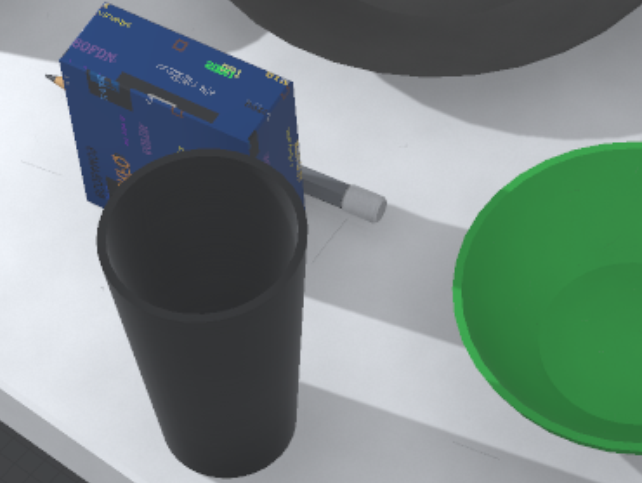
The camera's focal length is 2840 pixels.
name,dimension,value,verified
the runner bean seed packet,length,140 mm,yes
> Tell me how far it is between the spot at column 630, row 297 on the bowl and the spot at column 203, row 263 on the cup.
154 mm
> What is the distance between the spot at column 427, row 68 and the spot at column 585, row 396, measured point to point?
141 mm
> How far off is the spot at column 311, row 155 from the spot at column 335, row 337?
80 mm
